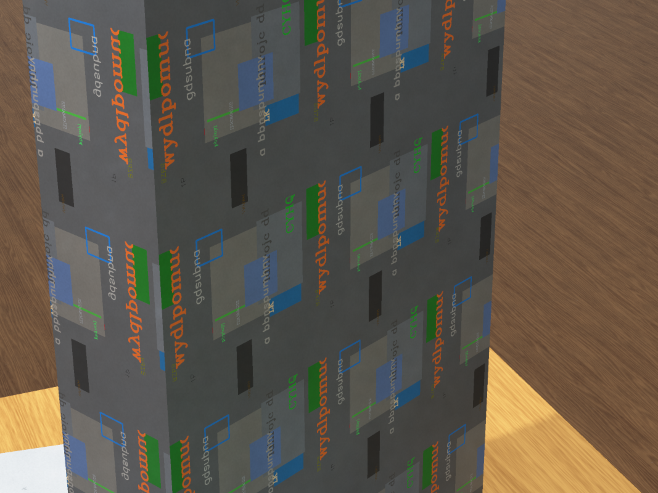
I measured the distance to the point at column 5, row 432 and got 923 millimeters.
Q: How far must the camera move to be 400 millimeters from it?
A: 523 millimeters
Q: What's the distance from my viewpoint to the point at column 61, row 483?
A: ~869 millimeters
